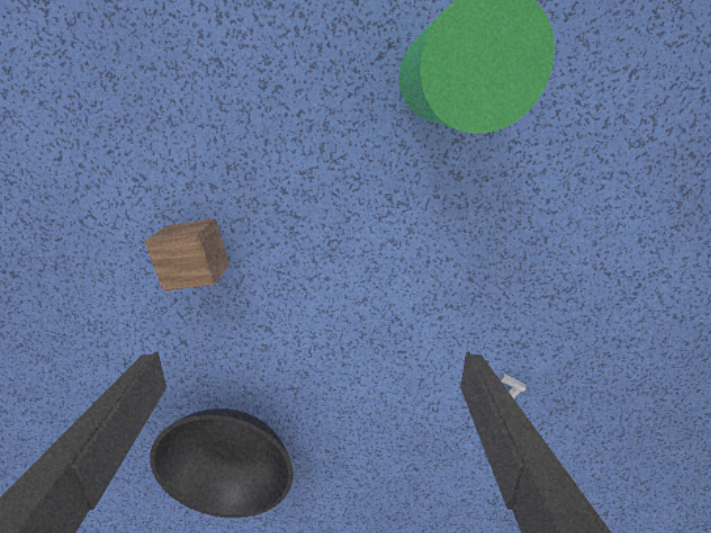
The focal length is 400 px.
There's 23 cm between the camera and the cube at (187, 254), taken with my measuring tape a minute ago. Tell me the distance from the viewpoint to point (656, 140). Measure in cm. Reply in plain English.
The camera is 23.5 cm from point (656, 140).
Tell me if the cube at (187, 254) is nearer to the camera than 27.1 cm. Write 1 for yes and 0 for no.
1
